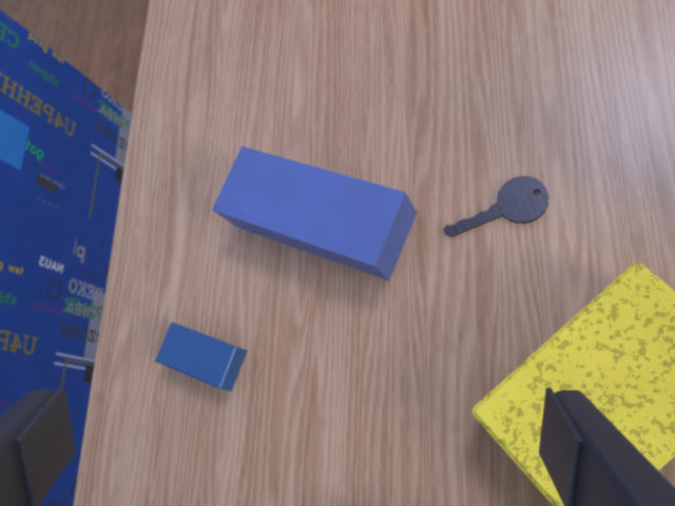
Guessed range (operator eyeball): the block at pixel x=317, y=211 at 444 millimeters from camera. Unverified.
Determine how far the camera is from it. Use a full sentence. The distance between the lens and the block at pixel x=317, y=211 is 337 millimeters.
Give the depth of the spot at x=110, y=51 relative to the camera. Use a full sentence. The camera sees the spot at x=110, y=51 at a depth of 1505 millimeters.
